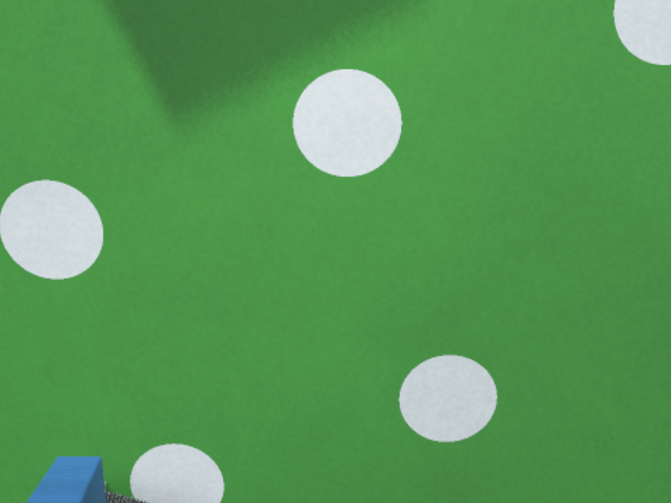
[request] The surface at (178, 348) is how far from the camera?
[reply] 0.123 m
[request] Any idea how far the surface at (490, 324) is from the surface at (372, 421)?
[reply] 0.025 m
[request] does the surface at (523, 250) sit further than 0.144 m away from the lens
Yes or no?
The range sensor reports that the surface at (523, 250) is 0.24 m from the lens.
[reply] yes
